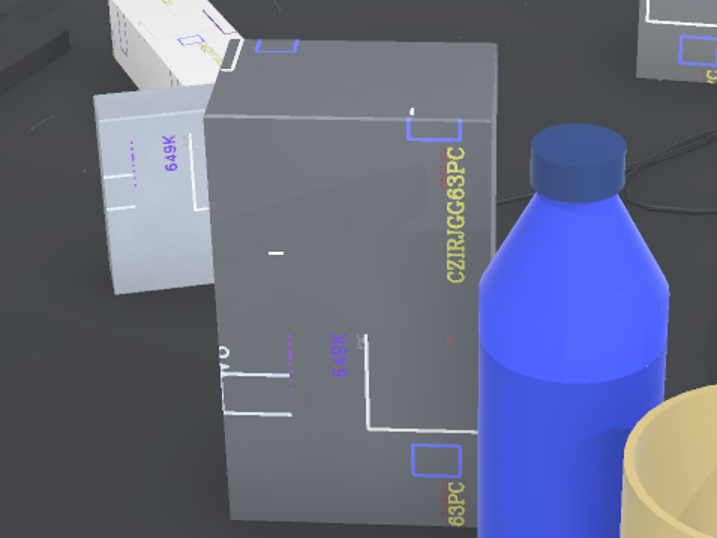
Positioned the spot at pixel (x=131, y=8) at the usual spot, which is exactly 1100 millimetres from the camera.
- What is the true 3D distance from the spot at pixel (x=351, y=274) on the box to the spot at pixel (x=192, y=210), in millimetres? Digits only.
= 200
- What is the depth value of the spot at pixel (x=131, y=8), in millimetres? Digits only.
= 1100
